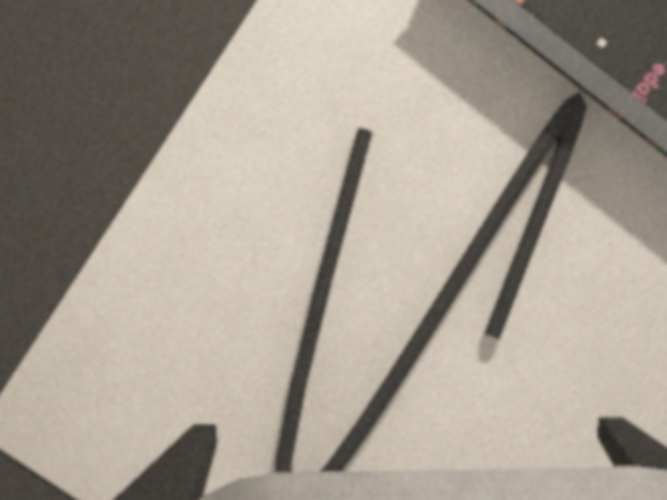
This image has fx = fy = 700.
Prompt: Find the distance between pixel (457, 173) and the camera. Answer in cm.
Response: 26.8

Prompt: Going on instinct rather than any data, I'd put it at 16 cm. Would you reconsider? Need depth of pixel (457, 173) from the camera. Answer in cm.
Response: 26.8

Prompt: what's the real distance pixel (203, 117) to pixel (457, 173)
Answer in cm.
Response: 10.1

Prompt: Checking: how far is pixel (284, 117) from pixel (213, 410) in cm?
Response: 11.4

